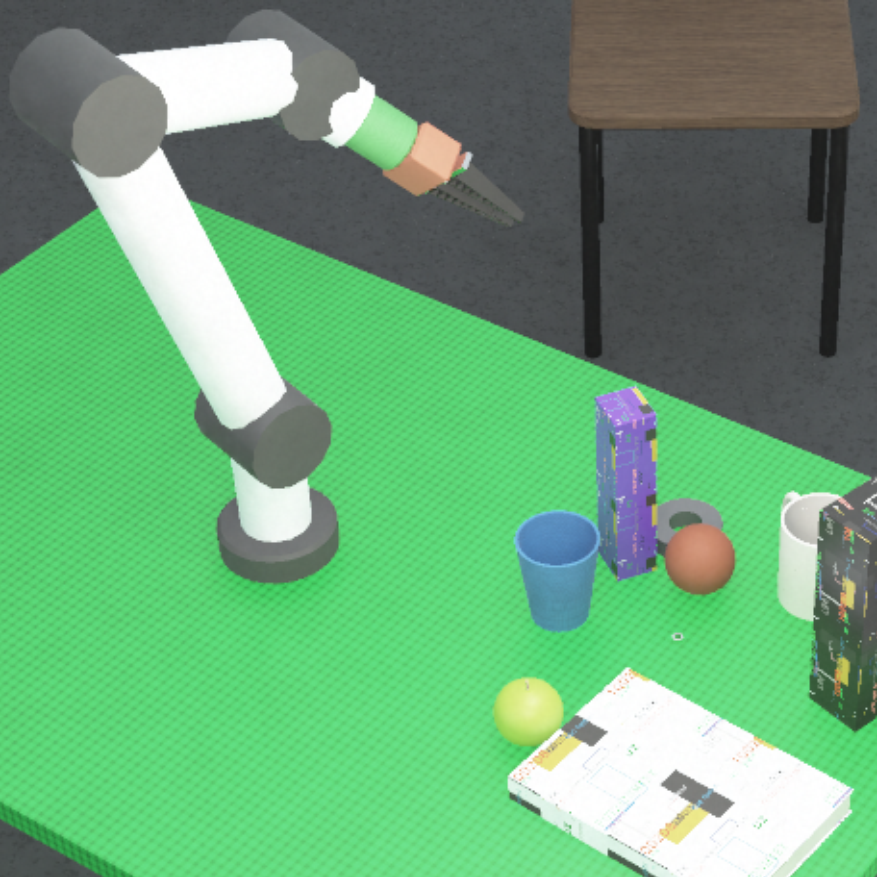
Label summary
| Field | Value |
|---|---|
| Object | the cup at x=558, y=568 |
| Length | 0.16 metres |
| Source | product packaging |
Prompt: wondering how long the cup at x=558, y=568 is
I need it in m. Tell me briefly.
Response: Using the given value, 0.16 metres.

